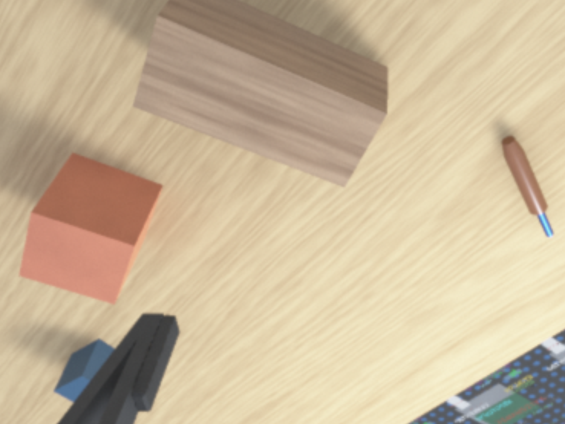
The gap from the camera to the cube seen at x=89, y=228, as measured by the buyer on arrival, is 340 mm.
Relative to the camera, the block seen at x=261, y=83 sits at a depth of 275 mm.
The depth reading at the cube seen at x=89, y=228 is 340 mm.
